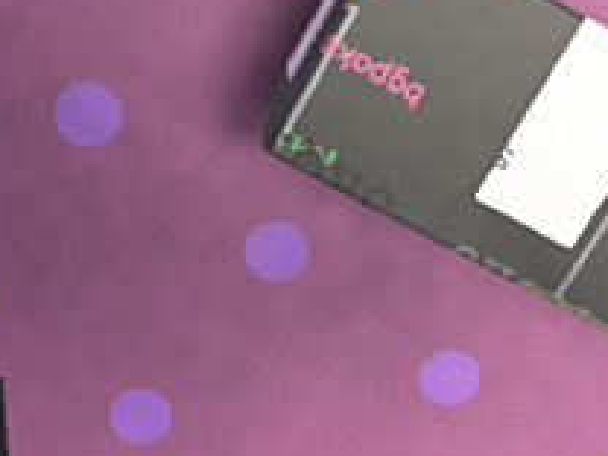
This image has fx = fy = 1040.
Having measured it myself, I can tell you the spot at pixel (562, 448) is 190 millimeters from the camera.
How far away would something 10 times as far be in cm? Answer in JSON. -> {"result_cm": 190}
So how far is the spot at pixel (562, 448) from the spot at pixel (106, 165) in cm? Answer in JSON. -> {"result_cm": 9.5}
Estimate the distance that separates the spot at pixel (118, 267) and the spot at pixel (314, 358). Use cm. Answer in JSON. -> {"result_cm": 3.7}
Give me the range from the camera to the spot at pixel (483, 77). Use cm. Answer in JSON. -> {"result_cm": 14}
